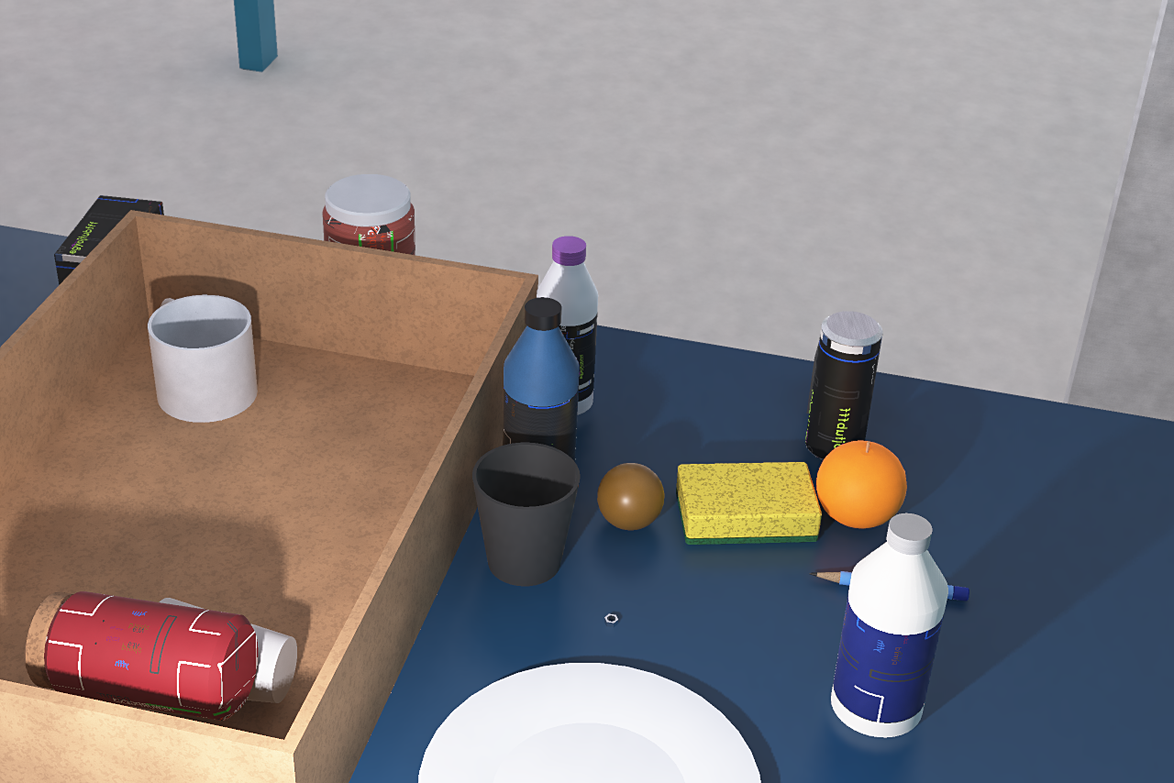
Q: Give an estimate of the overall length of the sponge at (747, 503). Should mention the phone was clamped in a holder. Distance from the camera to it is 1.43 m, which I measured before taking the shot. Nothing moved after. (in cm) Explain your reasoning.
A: Distance from the camera ≈ 143.0 cm (given)
Edge pixels: (678, 504), (817, 501)
Span in pixels = √((817 - 678)² + (504 - 501)²) = 139 px
Focal length ≈ 1700 px
True span = distance from the camera · span in pixels / focal length = 143.0 · 139 / 1700 = 11.7 cm
